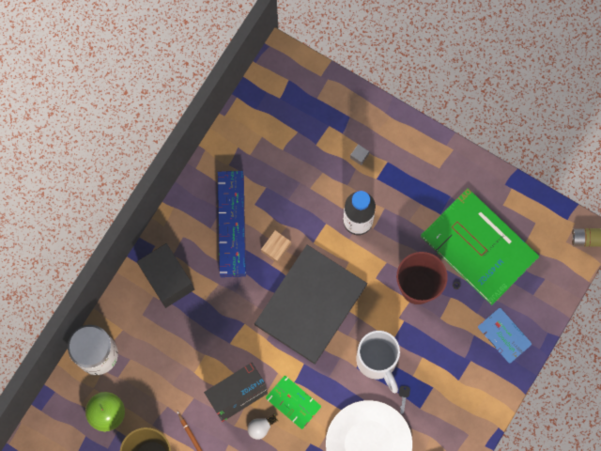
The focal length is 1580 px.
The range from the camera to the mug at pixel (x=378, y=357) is 9.1 ft.
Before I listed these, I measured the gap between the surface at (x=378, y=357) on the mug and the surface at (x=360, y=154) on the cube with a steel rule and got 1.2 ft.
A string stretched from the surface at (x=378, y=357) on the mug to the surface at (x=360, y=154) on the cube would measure 1.2 ft.
